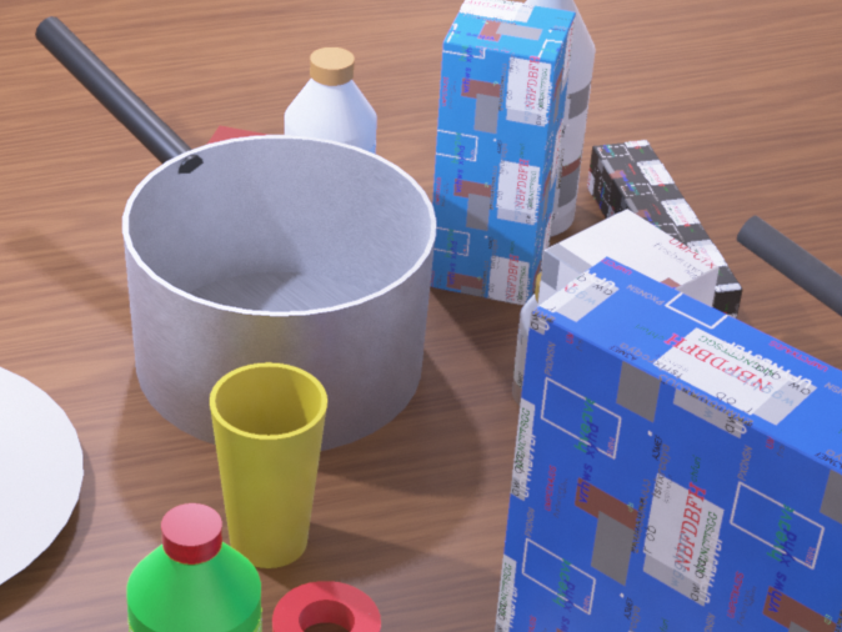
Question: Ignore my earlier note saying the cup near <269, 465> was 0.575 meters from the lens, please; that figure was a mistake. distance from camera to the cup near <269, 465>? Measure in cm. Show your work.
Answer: True size ≈ 12.3 cm
Edges: (268, 364), (268, 567)
Size in the image = 567 − 364 = 203 px
Focal length ≈ 1860 px
Depth = focal length × true size / size in the image = 1860 × 12.3 / 203 = 112.7 cm
